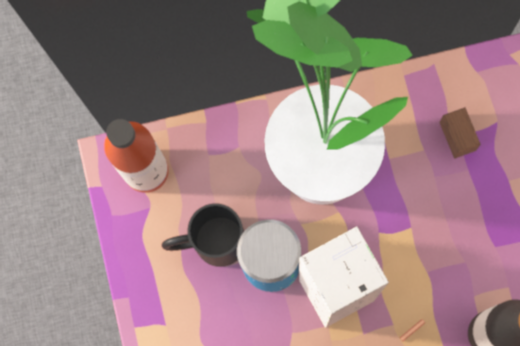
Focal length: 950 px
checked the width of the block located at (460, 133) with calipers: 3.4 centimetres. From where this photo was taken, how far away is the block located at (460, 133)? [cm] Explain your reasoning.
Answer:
Real size = 3.4 cm (your figure)
Endpoints: (446, 138), (472, 127)
Apparent size = √((472 - 446)² + (138 - 127)²) = 28 px
Distance from the camera = focal length · real size / apparent size = 950 · 3.4 / 28 = 115.4 cm
